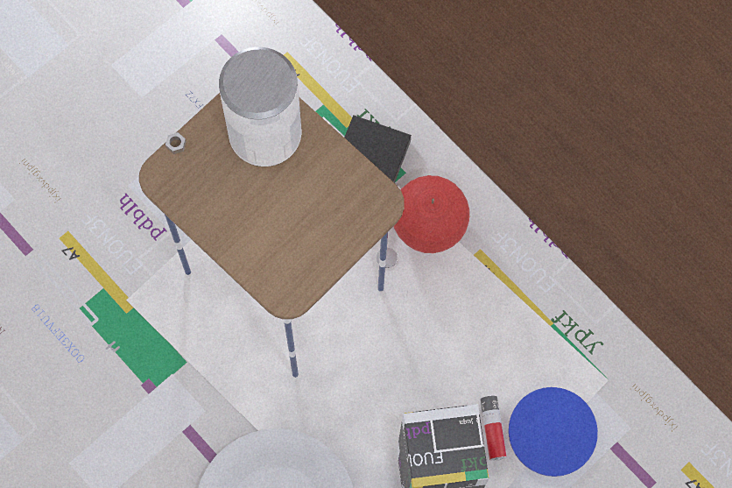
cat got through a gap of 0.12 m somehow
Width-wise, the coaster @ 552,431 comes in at 0.09 m.
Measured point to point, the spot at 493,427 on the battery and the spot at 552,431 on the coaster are 0.07 m apart.
